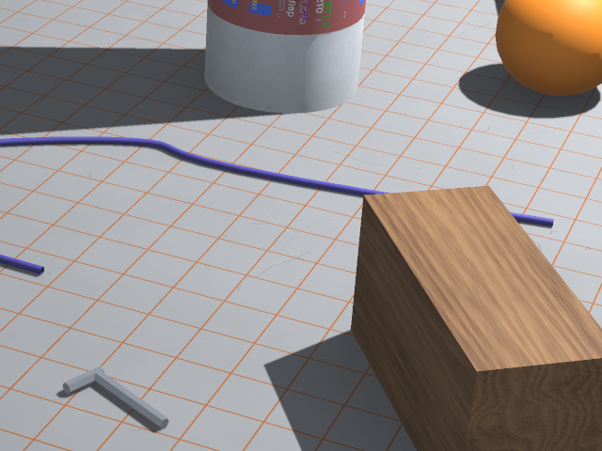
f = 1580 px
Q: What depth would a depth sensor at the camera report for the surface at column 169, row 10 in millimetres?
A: about 852mm
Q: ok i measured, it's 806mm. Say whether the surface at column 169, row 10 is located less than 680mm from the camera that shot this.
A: no
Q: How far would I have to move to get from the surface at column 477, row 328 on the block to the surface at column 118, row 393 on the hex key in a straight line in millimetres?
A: about 122mm
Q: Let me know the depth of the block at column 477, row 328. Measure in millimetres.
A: about 462mm
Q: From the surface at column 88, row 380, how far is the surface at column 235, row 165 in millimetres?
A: about 164mm
